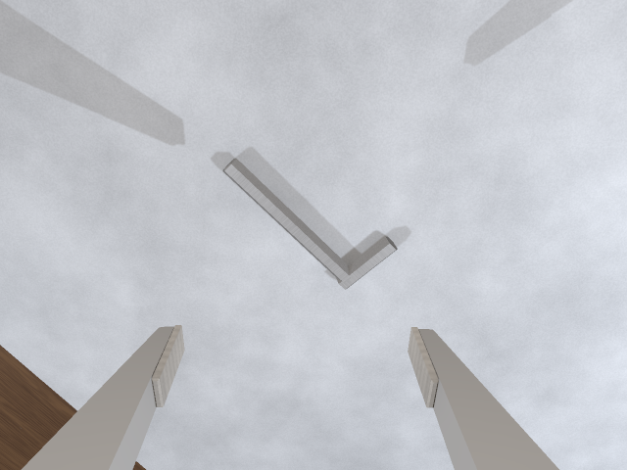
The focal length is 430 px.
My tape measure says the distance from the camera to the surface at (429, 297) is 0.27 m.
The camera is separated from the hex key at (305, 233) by 0.244 m.
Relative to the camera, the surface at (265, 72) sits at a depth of 0.218 m.
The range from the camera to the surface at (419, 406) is 0.308 m.
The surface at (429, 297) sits 0.27 m from the camera.
